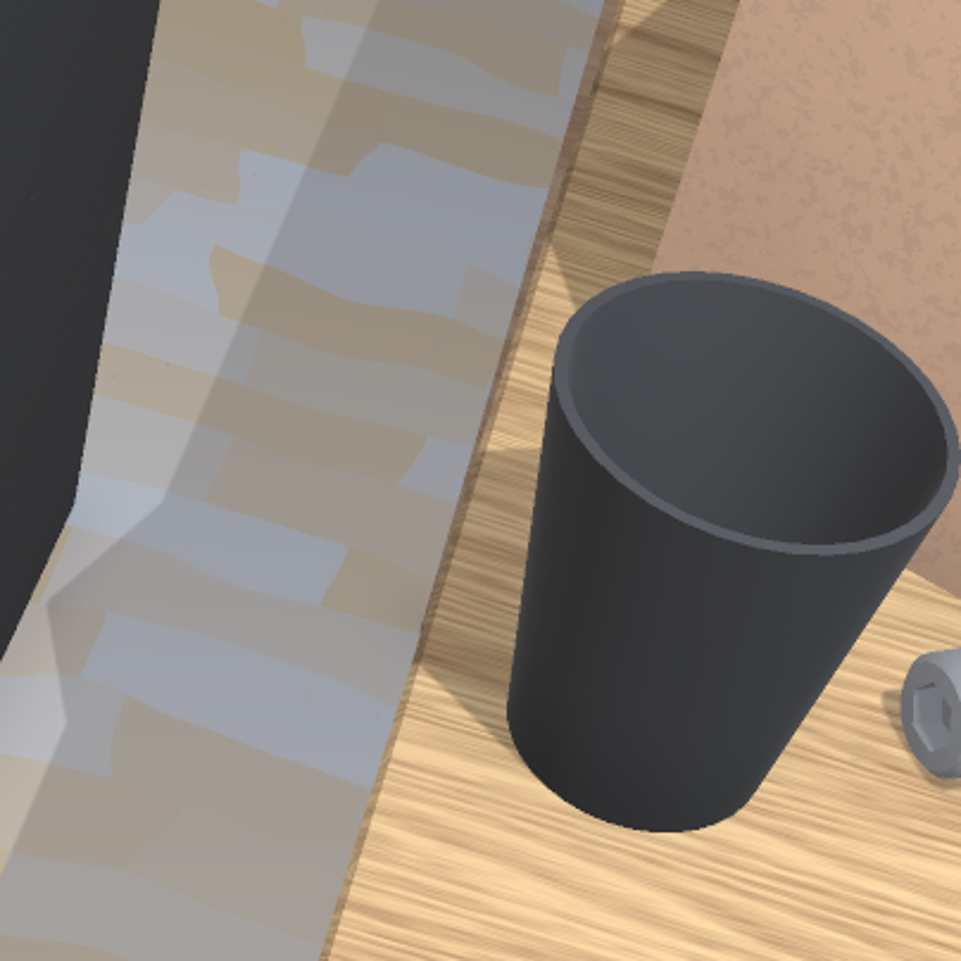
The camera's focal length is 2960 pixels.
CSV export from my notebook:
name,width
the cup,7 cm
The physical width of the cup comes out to 7 cm.
